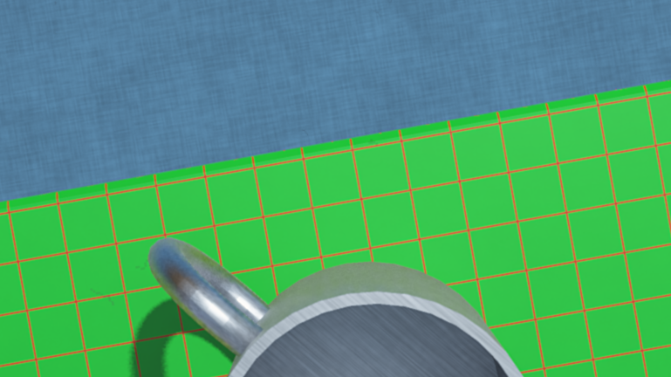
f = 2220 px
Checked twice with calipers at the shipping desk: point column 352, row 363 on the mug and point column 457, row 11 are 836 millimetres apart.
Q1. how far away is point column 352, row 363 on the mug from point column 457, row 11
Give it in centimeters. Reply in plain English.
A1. 83.6 cm, as you mentioned.

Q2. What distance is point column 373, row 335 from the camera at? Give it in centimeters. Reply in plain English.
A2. The depth is 59.6 cm.

